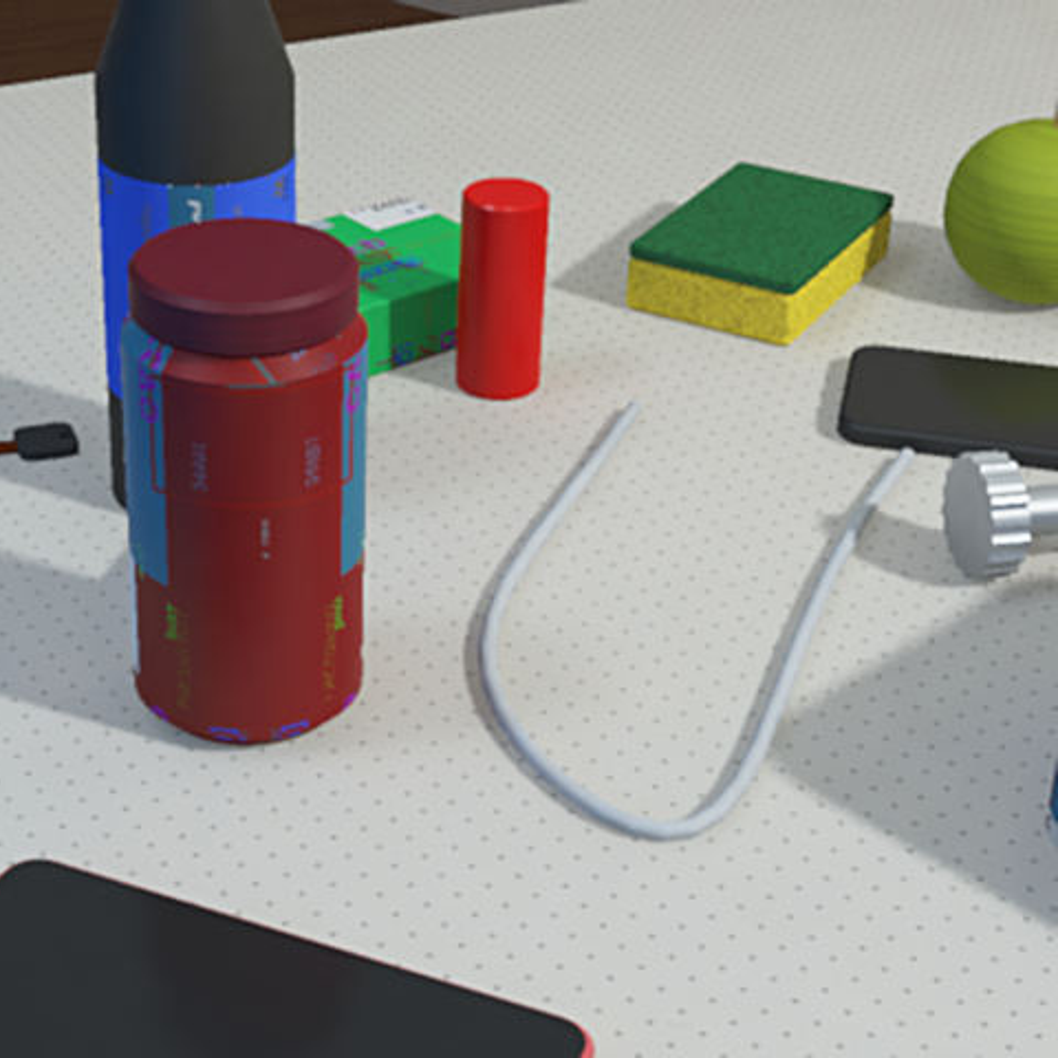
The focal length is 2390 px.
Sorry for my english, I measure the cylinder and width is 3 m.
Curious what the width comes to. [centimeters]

That 3 m doesn't fit this picture. I'd estimate 3cm.

